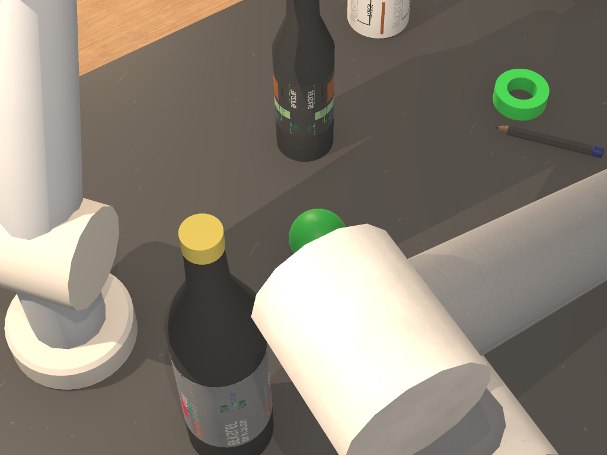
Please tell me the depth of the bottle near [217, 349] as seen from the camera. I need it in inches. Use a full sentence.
The bottle near [217, 349] sits 31.4in from the camera.
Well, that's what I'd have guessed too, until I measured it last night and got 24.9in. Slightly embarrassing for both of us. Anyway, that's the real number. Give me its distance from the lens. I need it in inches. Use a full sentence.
The z-distance from the camera to the bottle near [217, 349] is 24.9in.
